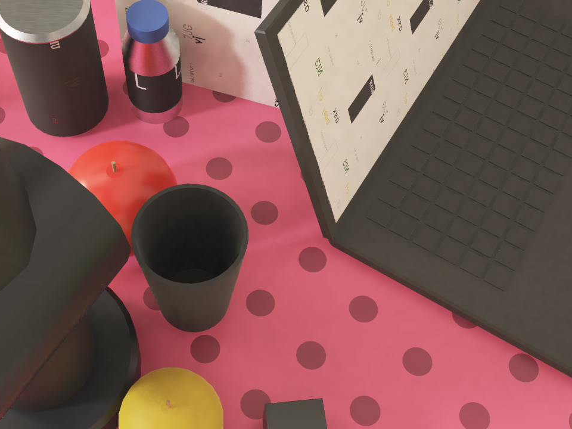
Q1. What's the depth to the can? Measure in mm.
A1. 591 millimetres

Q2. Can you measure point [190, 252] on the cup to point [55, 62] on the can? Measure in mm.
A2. 163 millimetres

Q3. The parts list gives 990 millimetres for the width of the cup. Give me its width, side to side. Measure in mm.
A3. I think there's been a mix-up: it looks like 69 millimetres, not 990 millimetres.

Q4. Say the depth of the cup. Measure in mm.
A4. 601 millimetres

